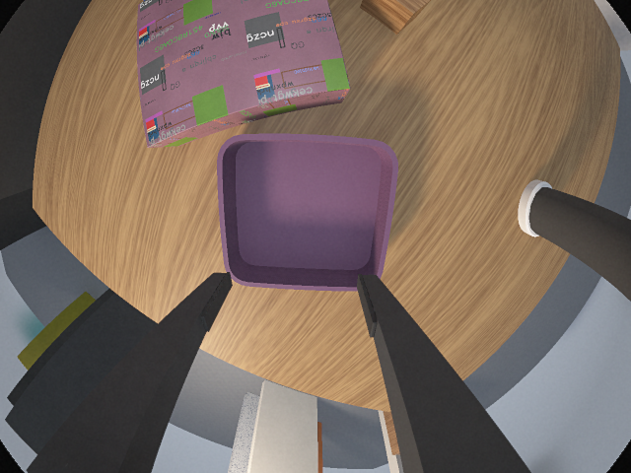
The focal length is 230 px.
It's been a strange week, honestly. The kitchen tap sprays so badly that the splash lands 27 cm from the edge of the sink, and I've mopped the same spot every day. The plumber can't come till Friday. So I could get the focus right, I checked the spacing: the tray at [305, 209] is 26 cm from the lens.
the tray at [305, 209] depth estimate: 26 cm
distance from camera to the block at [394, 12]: 15.1 cm
